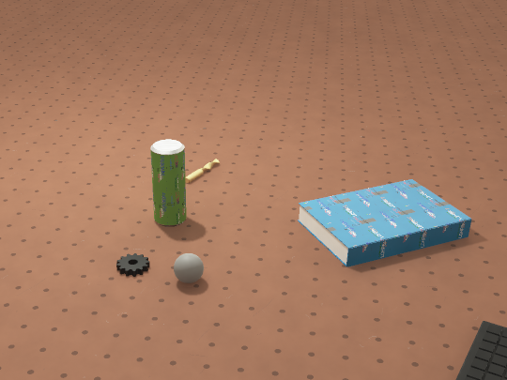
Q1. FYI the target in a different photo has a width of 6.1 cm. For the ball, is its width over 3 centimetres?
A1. Yes.

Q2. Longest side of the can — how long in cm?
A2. 14 centimetres.

